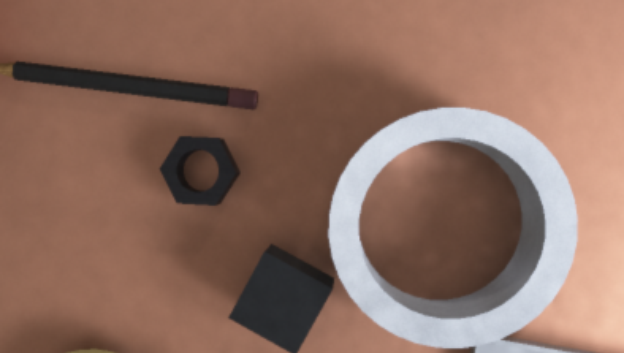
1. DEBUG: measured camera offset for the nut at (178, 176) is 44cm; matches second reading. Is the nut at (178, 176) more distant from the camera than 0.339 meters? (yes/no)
Yes.
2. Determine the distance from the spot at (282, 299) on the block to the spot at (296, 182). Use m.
0.07 meters.
